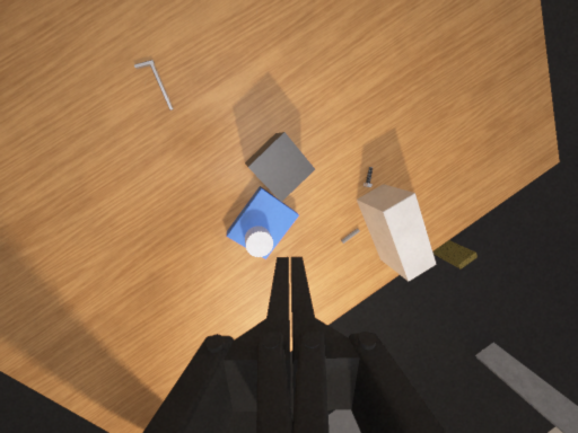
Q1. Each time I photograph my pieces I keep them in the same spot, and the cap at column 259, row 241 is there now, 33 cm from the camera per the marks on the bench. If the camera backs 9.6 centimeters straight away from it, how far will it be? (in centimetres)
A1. 42.6 centimeters

